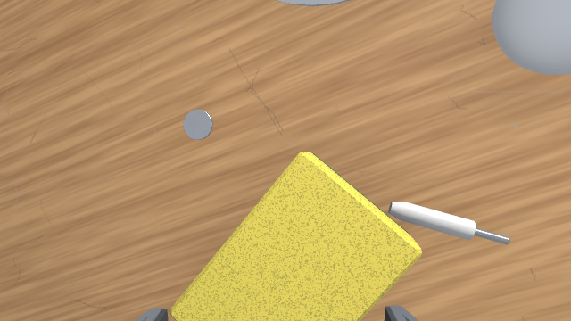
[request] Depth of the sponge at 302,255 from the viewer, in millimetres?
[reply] ~156 mm.
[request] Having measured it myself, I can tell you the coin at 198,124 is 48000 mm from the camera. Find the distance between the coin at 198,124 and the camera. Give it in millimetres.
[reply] About 195 mm, going by the photo. Is 48000 mm a typo?
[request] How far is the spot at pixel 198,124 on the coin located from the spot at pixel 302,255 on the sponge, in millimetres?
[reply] ~99 mm.
